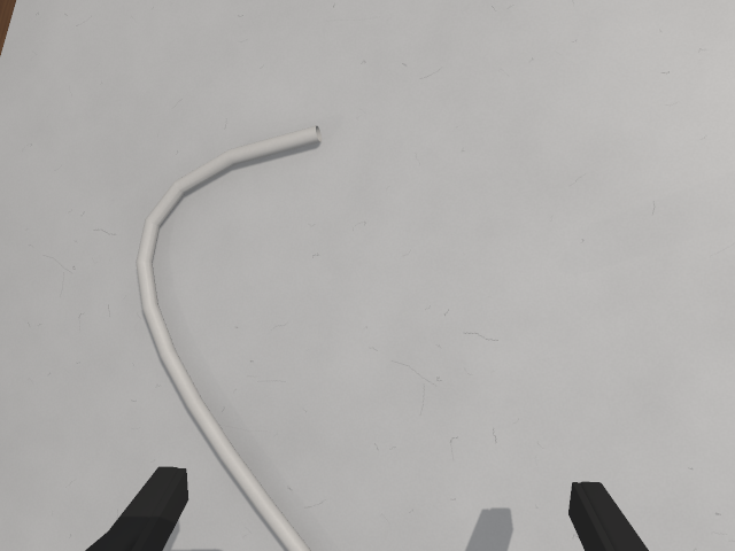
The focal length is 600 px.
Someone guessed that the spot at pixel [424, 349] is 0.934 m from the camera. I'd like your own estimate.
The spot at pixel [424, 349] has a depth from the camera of 0.206 m.
